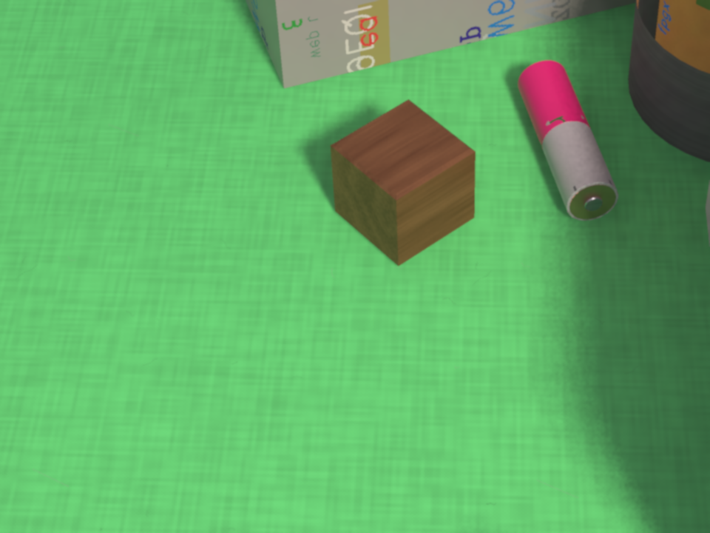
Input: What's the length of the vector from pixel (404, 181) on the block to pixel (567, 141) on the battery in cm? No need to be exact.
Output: around 7 cm
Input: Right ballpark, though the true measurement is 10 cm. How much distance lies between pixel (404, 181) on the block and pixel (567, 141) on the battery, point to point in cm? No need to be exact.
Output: 10 cm
